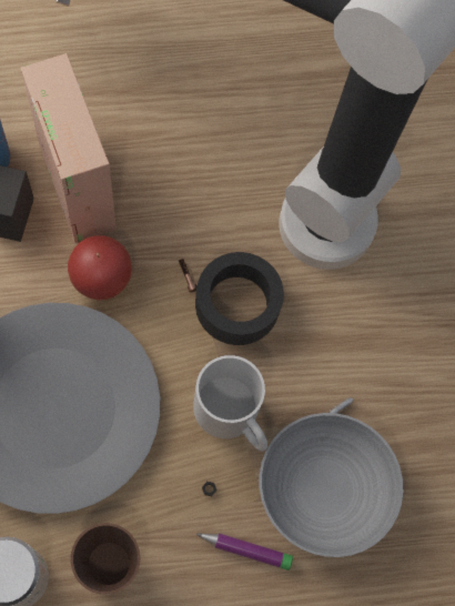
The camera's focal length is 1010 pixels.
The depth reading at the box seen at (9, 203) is 1.254 m.
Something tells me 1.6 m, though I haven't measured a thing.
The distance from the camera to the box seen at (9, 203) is 1.254 m.
